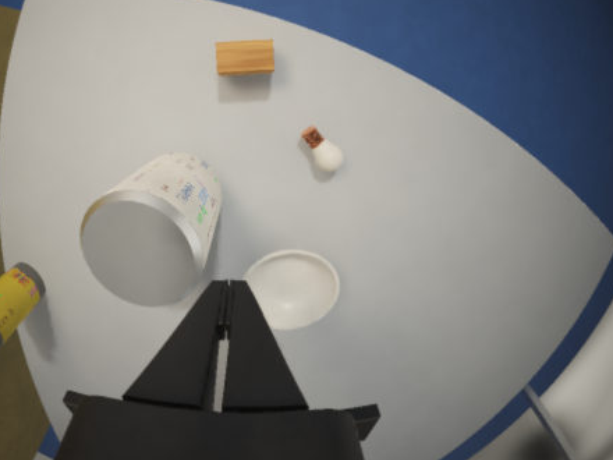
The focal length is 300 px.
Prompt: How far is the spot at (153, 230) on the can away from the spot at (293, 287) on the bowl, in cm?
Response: 17.8 centimeters

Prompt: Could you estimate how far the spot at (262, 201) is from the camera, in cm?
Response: 25 centimeters

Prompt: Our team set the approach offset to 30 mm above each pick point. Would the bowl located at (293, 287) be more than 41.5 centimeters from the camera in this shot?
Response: no

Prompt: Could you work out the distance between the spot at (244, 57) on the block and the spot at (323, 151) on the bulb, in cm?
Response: 9.1 centimeters

